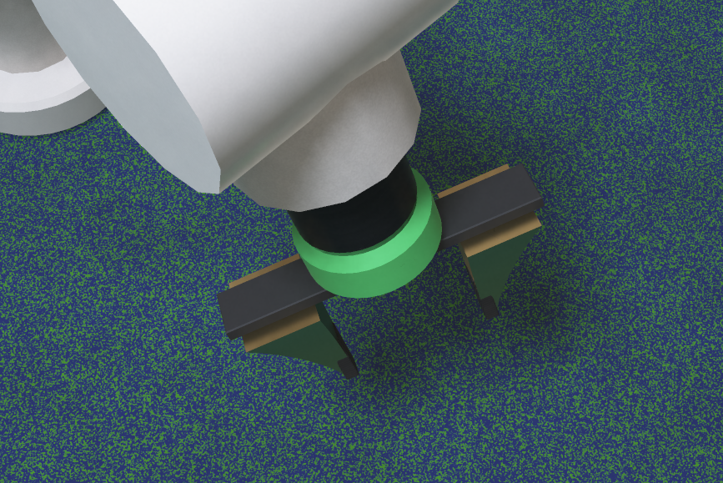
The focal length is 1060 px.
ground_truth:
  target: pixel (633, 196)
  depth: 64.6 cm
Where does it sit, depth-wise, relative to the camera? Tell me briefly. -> 64.6 cm, going by the figure you gave.
